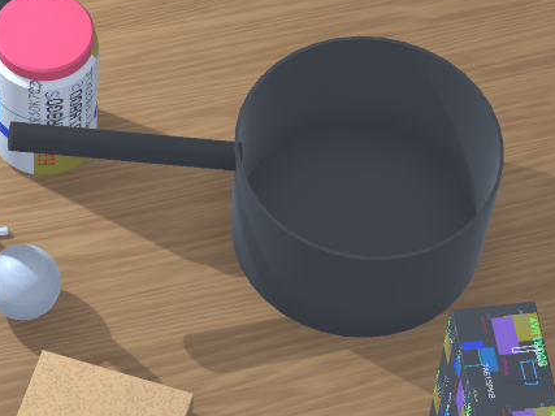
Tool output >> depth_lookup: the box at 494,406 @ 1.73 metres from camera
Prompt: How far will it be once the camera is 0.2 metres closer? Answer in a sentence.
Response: It works out to 1.53 metres.

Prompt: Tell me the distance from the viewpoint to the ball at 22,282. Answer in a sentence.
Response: The ball at 22,282 is at a depth of 1.85 metres.

